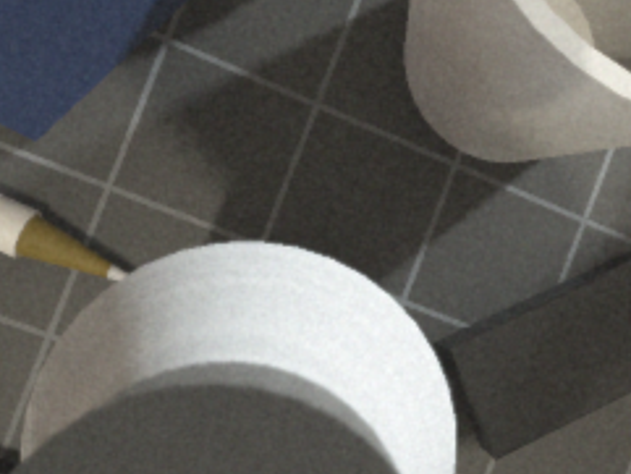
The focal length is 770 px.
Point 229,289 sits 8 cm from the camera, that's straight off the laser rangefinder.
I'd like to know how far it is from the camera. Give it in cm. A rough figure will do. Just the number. 8
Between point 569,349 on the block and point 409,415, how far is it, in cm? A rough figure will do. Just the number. 11
